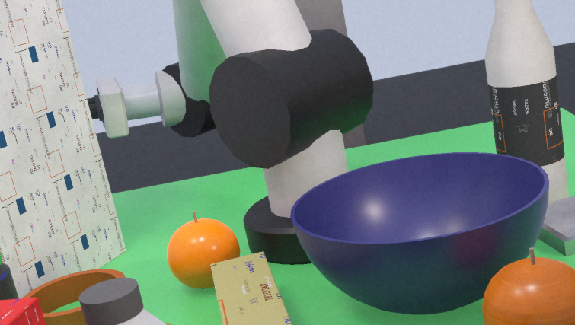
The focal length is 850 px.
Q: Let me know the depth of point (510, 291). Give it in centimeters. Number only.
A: 50
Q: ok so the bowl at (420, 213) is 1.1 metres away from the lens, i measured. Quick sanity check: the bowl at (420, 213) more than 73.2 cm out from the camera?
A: Yep
